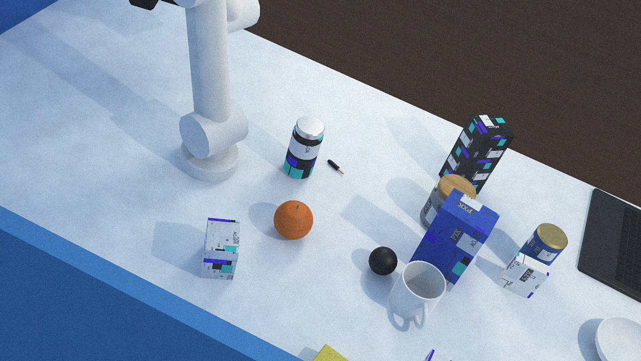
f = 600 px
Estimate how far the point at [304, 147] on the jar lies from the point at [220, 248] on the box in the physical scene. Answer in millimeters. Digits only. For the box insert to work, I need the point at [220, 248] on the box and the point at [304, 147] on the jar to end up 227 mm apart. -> 311
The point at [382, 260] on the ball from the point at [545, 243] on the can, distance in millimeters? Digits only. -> 331
